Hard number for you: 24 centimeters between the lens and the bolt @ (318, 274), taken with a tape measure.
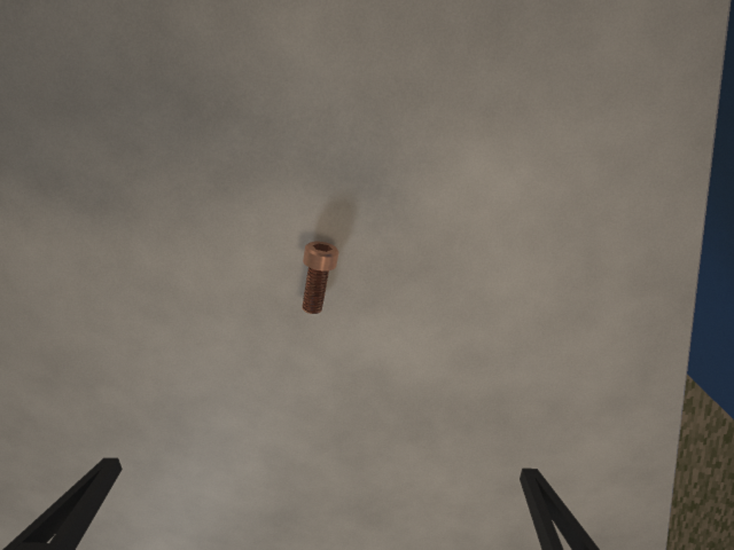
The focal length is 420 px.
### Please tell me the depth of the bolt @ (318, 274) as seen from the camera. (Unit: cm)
24 centimeters

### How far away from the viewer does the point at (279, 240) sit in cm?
24.8 centimeters

